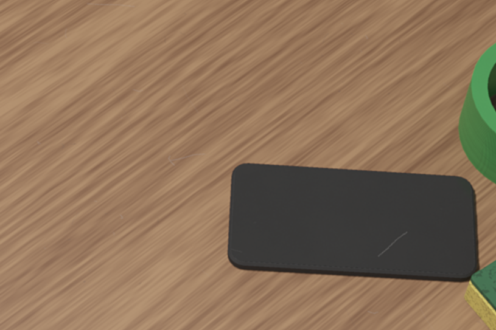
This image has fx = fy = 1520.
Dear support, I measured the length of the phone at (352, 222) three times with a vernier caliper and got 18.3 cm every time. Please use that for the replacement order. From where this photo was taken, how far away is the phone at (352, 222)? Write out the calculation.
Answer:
Physical span ≈ 18.3 cm, as given
Edge pixels: (229, 215), (475, 229)
Span in the image = √((475 − 229)² + (229 − 215)²) = 246 px
Distance from the camera = focal length × physical span / span in the image = 1520 × 18.3 / 246 = 113.1 cm
